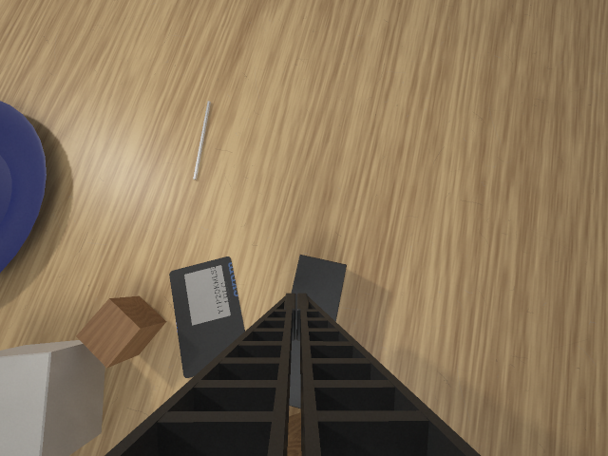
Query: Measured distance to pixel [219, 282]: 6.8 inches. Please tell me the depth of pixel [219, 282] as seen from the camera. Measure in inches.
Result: It's 6.8 inches away.
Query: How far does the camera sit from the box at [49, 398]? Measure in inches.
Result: Depth: 5.2 inches.
